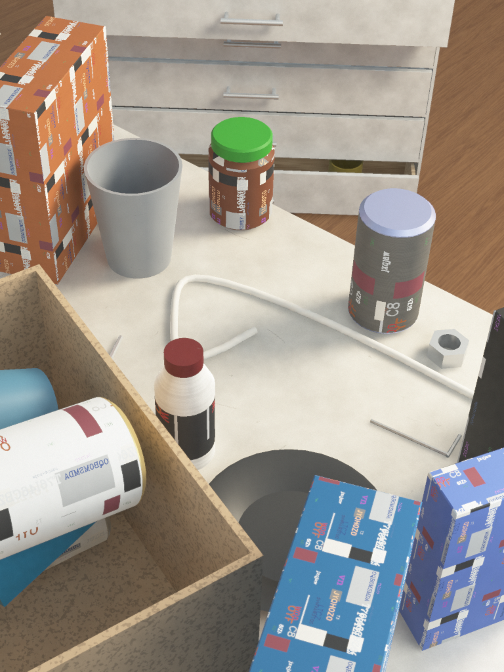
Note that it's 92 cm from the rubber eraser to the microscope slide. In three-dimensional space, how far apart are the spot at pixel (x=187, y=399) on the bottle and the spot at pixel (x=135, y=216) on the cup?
22.9 cm
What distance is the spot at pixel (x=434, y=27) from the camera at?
209.8 cm
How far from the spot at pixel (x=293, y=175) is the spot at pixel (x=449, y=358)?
152.8 cm
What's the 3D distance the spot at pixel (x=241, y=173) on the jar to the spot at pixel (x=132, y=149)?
10.5 cm
